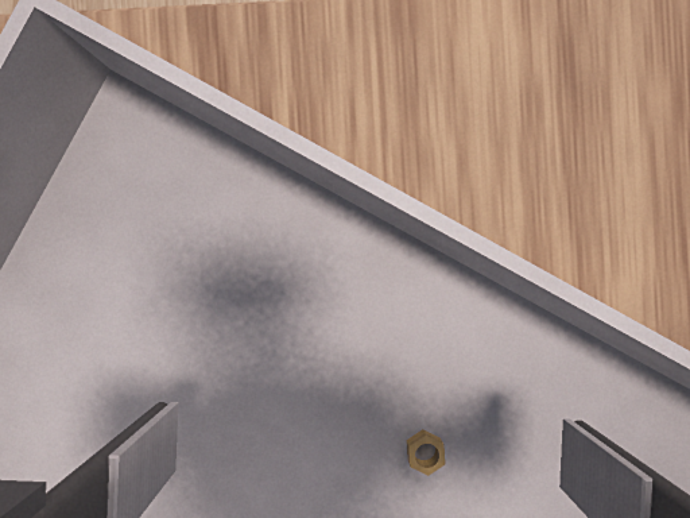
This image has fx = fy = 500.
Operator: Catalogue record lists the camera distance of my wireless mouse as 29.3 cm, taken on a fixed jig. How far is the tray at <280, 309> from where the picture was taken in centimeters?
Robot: about 18.5 centimetres
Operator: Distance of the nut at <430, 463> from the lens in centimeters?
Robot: about 18.3 centimetres
